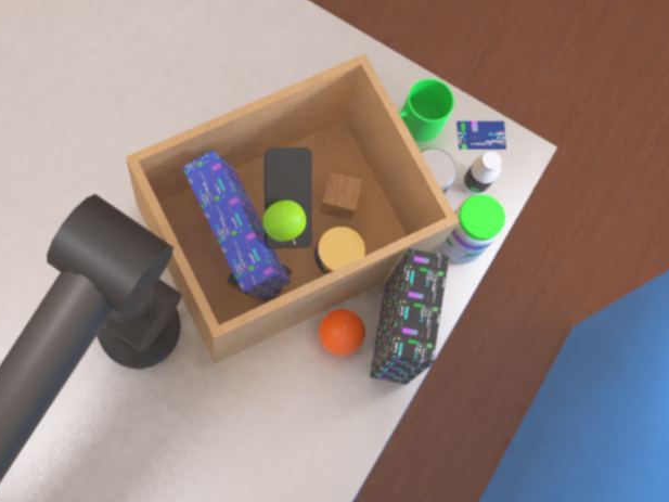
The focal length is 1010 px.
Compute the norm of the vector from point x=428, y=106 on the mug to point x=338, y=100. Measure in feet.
Close to 0.7 ft.
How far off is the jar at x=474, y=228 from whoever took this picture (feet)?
The jar at x=474, y=228 sits about 5.2 ft away.
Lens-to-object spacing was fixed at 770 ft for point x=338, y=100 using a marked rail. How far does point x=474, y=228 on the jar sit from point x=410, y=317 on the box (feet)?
It comes to 0.7 ft.
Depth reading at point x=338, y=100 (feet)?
Roughly 5.4 ft. The 770 ft figure must have the wrong number or unit.
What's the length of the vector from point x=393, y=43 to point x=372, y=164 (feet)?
The distance is about 3.4 ft.
